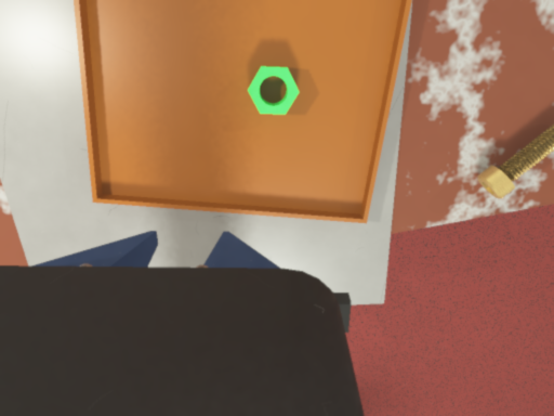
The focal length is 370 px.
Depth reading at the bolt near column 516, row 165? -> 35.4 centimetres
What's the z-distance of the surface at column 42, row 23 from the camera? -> 31.5 centimetres
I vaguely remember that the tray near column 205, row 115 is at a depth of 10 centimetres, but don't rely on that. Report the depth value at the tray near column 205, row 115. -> 34.5 centimetres
